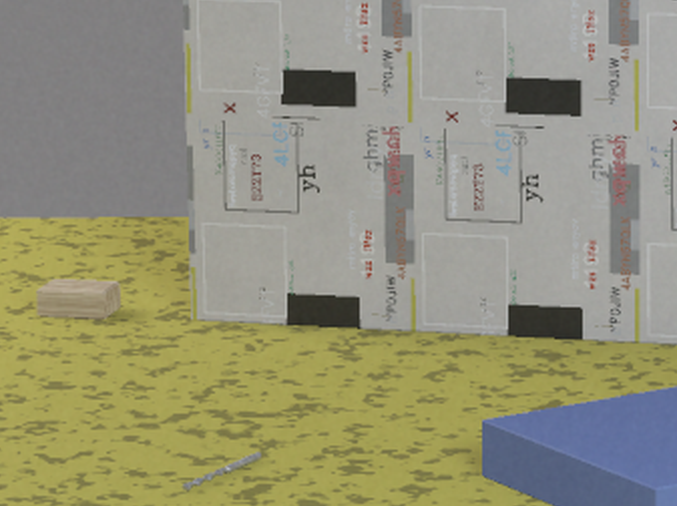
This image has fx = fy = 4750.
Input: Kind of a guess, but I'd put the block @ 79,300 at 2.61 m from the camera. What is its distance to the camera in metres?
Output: I'd estimate 2.23 m.
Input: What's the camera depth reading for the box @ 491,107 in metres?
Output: About 2.16 m.
